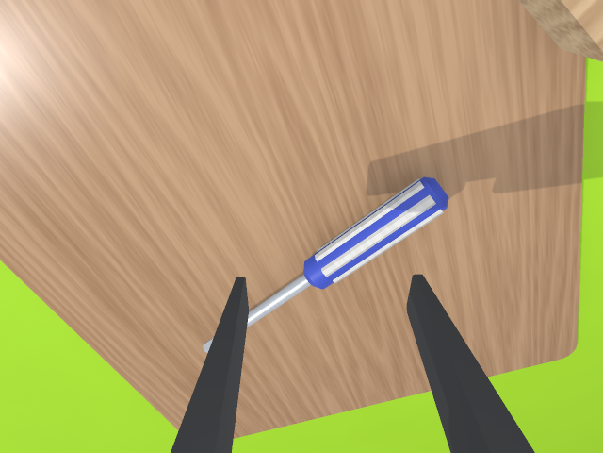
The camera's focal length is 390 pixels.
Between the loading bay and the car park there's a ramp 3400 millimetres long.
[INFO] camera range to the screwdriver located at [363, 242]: 166 millimetres.
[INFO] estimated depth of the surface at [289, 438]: 283 millimetres.
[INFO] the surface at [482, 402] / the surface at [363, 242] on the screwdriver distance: 90 millimetres.
